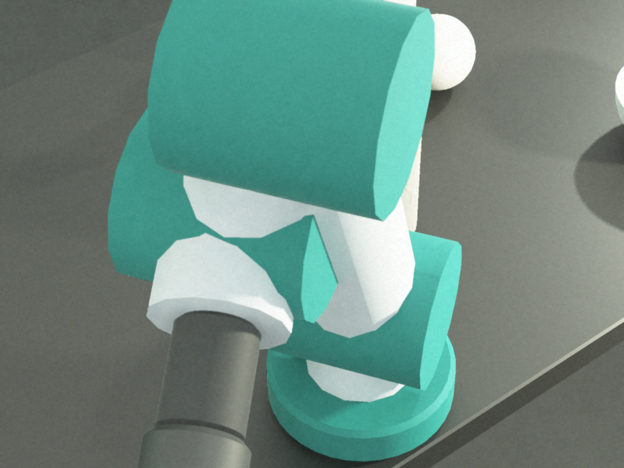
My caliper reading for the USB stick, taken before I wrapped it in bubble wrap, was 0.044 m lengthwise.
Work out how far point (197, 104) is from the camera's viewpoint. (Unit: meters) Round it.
Estimated at 0.65 m.

